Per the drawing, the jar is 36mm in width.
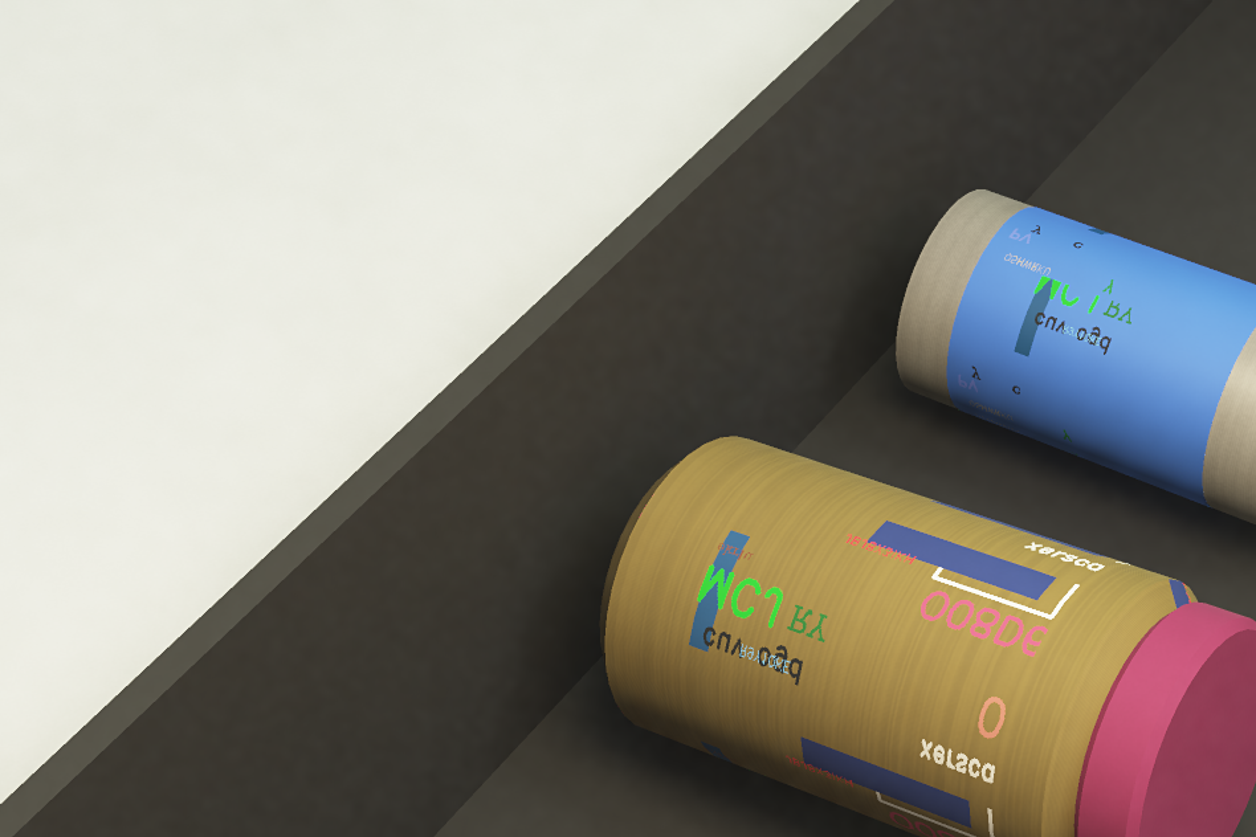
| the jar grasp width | 36mm |
